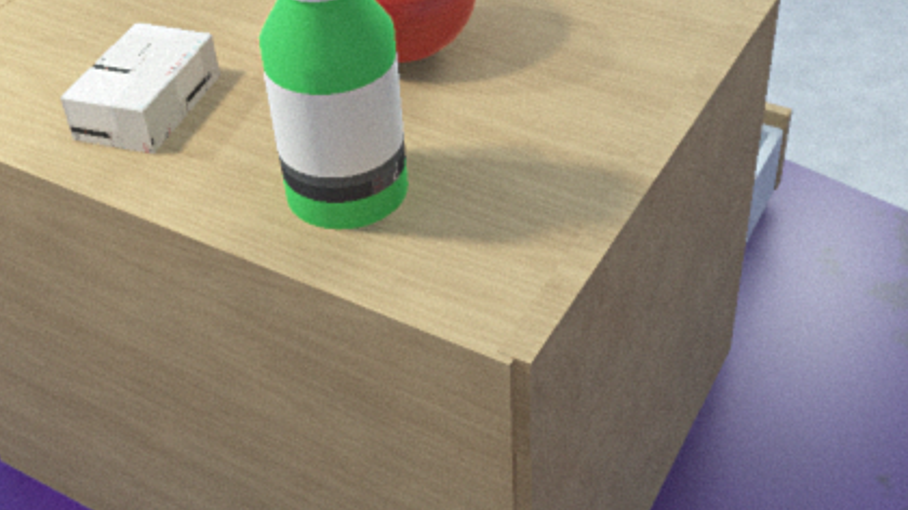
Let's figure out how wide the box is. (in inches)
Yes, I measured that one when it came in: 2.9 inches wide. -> 2.9
